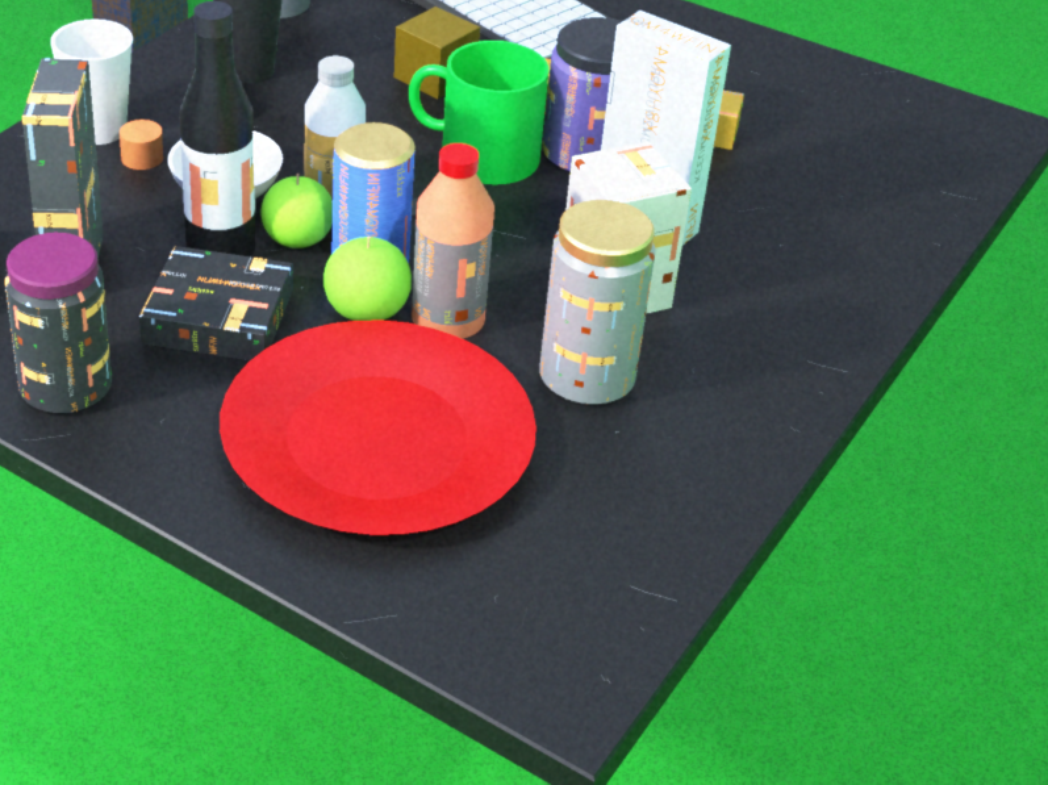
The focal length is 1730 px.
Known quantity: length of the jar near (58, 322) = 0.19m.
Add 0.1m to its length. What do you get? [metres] 0.29m
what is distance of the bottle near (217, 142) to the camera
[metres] 1.92m
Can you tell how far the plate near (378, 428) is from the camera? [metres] 1.8m
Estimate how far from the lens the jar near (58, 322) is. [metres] 1.74m
